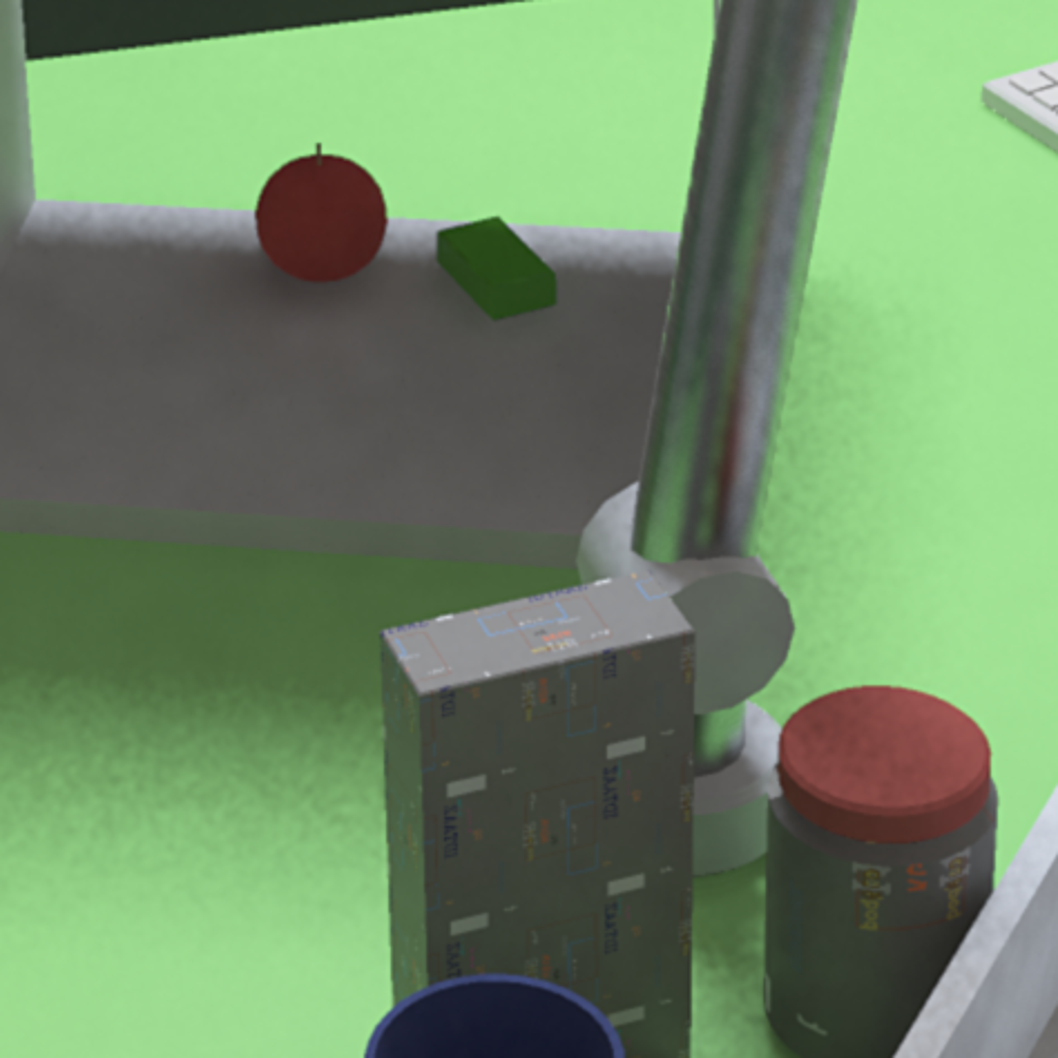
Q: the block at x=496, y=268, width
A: It's about 0.04 meters across.
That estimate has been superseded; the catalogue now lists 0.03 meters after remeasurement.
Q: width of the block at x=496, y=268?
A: 0.03 meters
